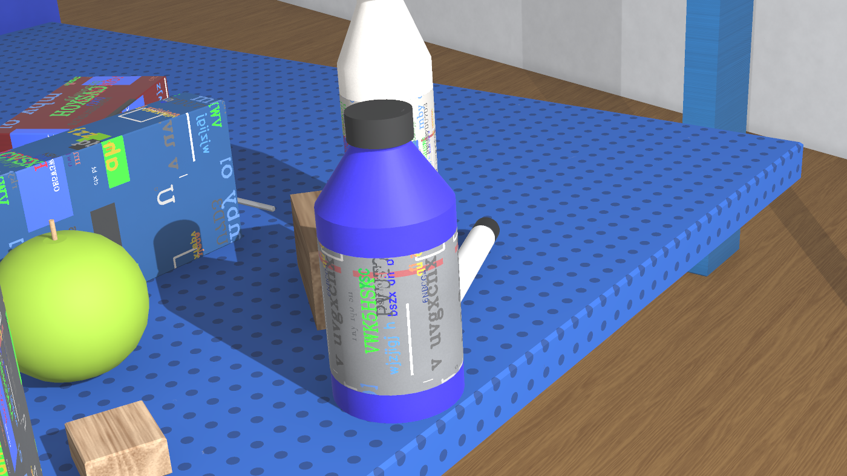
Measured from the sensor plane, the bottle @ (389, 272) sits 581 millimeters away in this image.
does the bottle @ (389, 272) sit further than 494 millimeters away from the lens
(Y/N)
Y.

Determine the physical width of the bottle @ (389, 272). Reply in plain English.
The bottle @ (389, 272) has a width of 71 millimeters.

